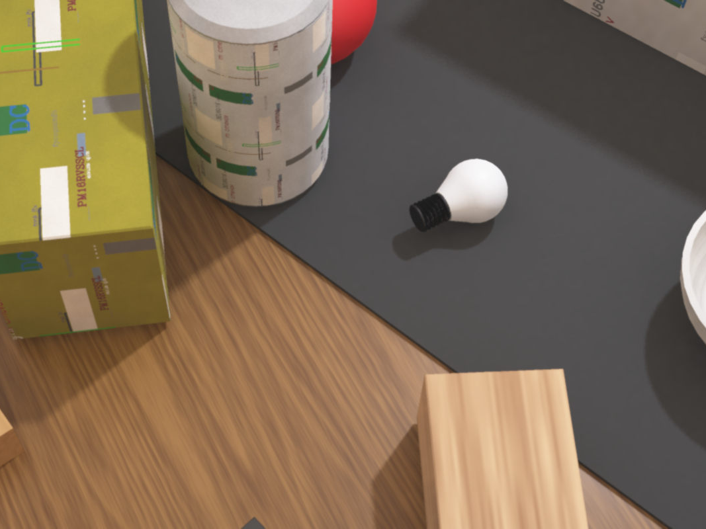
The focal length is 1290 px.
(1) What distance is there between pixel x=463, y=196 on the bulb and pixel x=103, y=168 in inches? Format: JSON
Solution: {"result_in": 6.3}
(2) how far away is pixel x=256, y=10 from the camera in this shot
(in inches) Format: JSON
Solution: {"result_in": 19.5}
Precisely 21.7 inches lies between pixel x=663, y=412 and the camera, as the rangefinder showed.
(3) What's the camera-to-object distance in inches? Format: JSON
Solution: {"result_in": 21.7}
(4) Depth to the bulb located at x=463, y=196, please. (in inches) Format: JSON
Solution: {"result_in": 22.7}
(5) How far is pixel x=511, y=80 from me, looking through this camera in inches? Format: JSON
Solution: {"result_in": 25.2}
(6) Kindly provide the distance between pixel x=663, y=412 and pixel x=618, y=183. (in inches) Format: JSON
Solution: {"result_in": 4.7}
